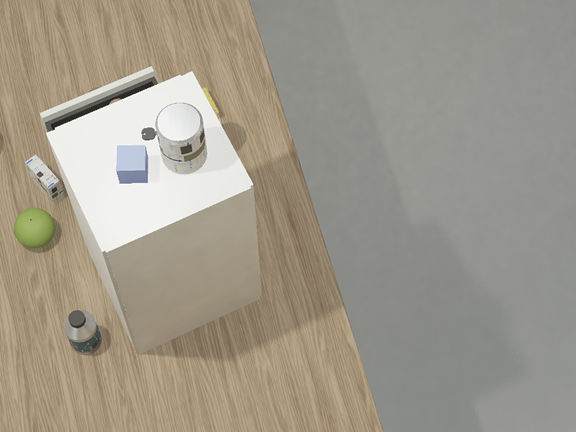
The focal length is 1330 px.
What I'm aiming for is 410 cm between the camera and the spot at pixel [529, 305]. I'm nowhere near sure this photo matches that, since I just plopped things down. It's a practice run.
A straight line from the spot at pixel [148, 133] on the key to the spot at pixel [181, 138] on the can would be 14 cm long.
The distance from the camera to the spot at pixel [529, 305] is 326 cm.
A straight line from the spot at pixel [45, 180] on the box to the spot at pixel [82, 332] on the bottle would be 33 cm long.
